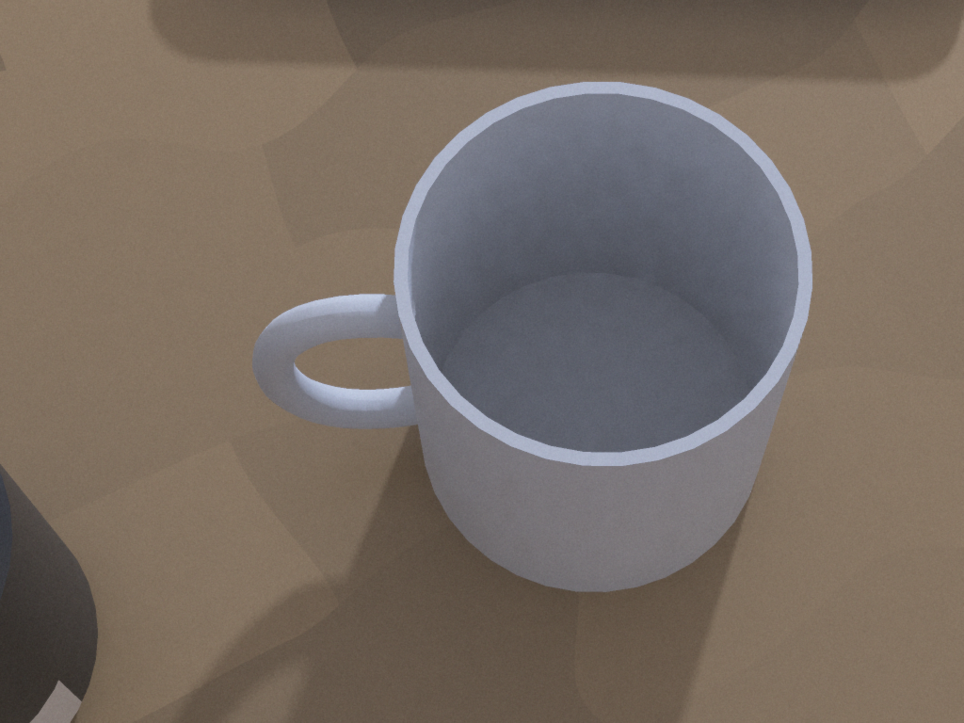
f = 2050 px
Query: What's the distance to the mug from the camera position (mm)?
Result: 548
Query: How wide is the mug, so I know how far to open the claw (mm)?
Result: 105
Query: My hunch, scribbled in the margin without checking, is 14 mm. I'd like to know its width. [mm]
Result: 105
